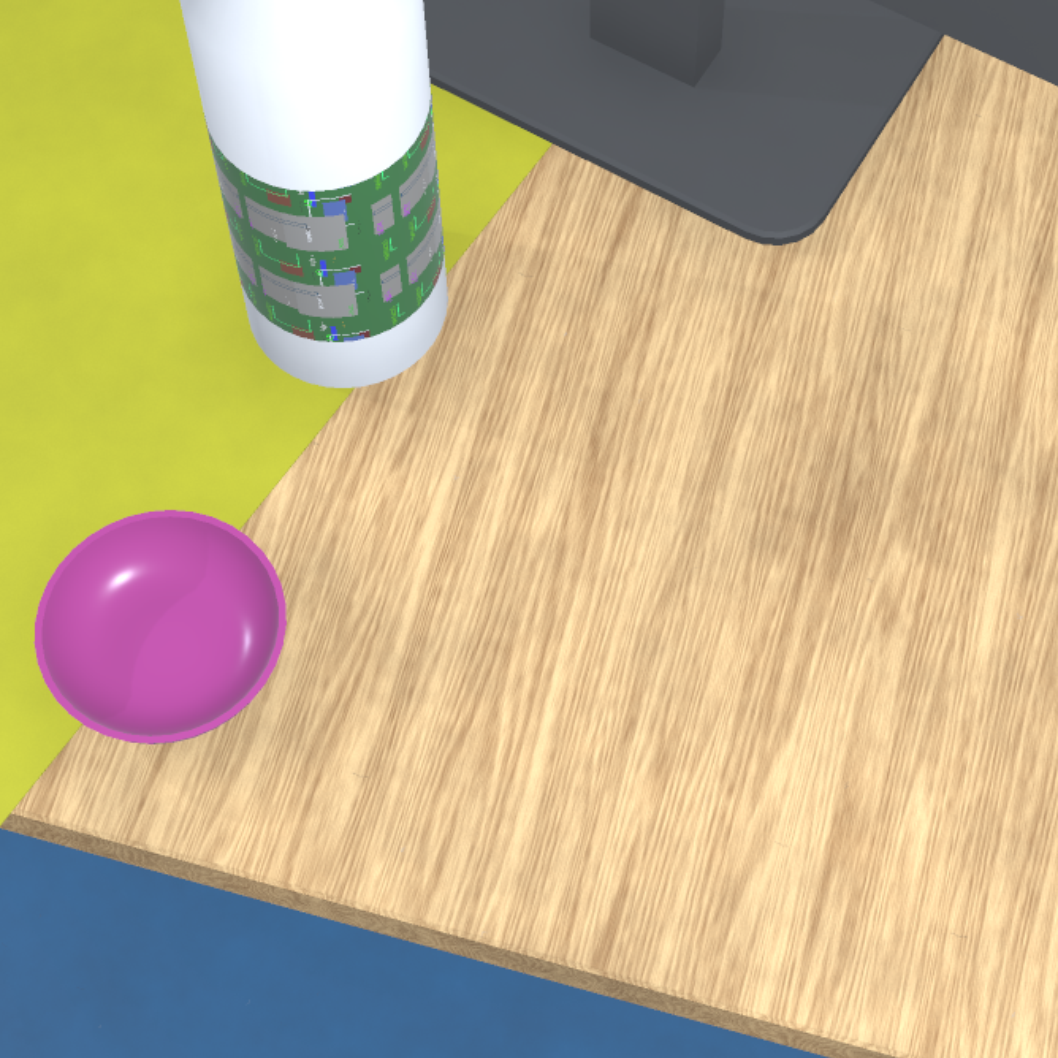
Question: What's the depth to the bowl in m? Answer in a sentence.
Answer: The bowl has a depth from the camera of 1.05 meters.

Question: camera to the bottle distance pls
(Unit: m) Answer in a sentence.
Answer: The bottle sits 0.929 meters from the camera.

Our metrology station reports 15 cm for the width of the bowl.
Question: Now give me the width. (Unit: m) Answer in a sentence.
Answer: Width-wise, the bowl comes in at 0.15 meters.

